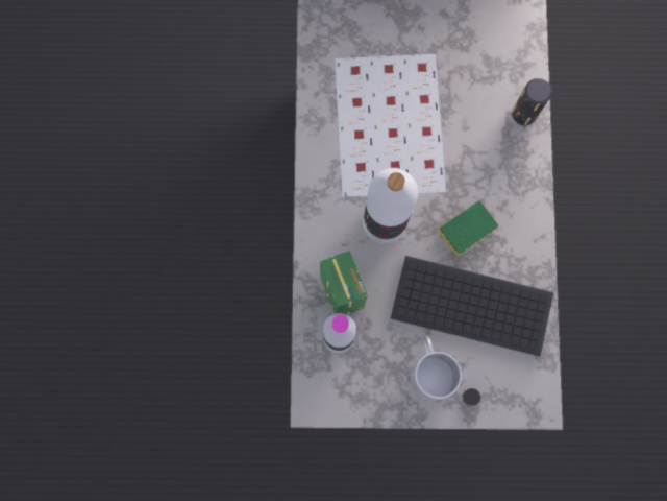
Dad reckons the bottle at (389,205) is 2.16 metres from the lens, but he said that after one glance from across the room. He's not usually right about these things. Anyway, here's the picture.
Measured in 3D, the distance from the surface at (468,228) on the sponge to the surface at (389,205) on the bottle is 0.29 metres.
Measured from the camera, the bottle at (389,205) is 1.6 metres away.
